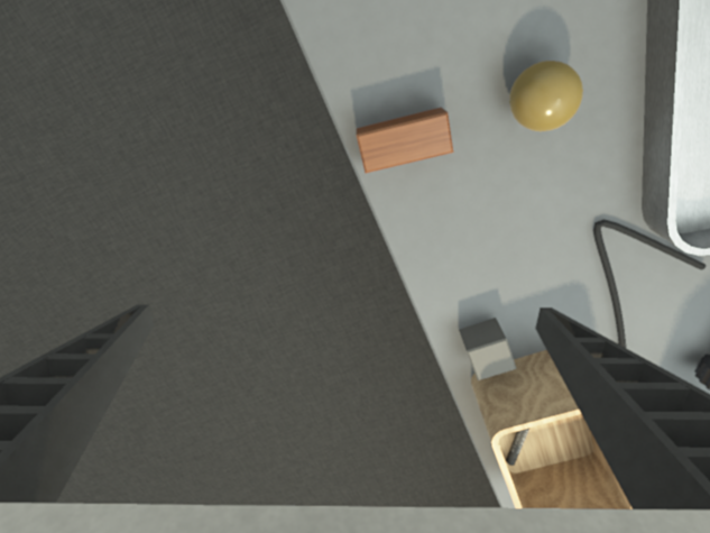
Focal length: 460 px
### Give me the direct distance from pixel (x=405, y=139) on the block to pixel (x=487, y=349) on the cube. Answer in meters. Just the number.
0.179

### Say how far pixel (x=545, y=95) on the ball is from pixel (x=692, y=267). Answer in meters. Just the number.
0.21

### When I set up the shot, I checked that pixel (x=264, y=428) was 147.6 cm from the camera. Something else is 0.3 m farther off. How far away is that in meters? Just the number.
1.776

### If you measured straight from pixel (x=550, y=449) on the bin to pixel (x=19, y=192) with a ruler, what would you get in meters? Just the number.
1.288

